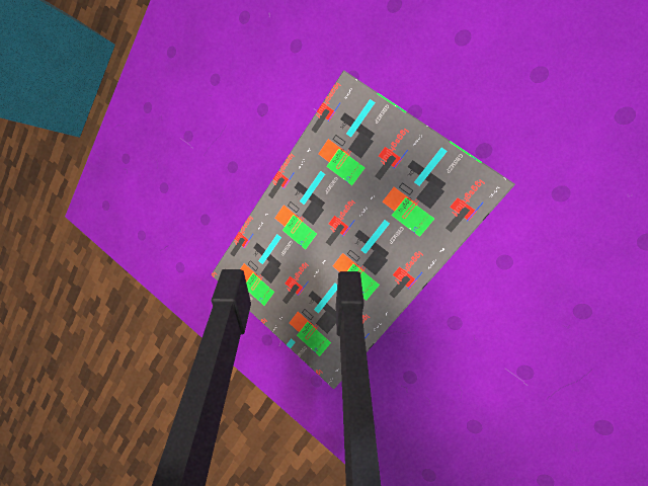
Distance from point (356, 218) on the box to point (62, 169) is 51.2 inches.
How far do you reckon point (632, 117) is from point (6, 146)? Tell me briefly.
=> Straight-line distance, point (632, 117) to point (6, 146): 66.2 inches.
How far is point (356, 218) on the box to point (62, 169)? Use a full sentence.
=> Between point (356, 218) on the box and point (62, 169), the distance is 51.2 inches.
